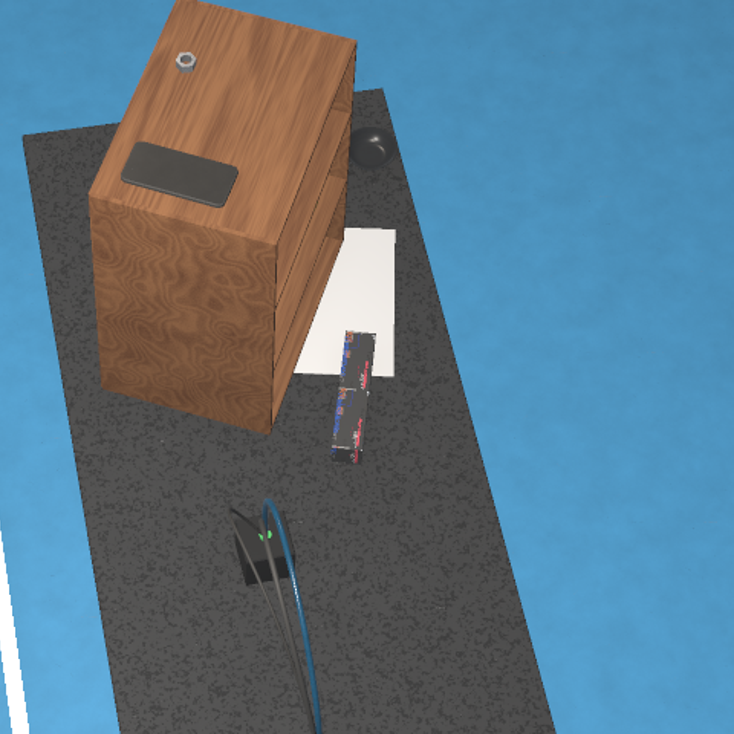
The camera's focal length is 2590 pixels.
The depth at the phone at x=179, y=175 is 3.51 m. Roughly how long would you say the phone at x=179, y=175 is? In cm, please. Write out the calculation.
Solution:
Depth ~ 351.0 cm (your figure)
Edge pixels: (128, 160), (231, 188)
Size in pixels = sqrt((231 - 128)**2 + (188 - 160)**2) = 107 px
True size = depth * size in pixels / focal length = 351.0 * 107 / 2590 = 14.5 cm
